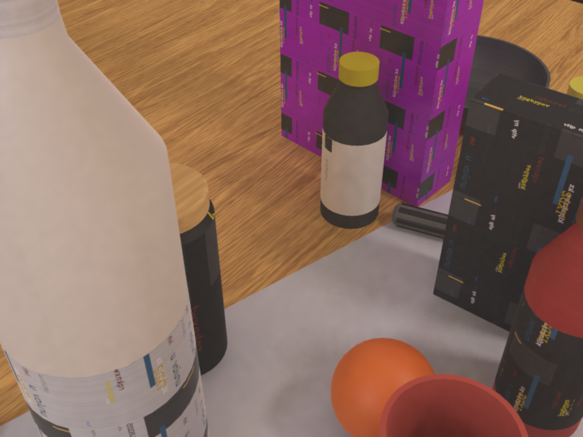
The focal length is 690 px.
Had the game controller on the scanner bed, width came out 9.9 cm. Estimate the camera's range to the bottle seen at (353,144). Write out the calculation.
True size ≈ 5.0 cm
Edge pixels: (322, 138), (385, 142)
Size in pixels = sqrt((385 - 322)^2 + (142 - 138)^2) = 63 px
Distance from the camera = focal length * true size / size in pixels = 690 * 5.0 / 63 = 54.8 cm
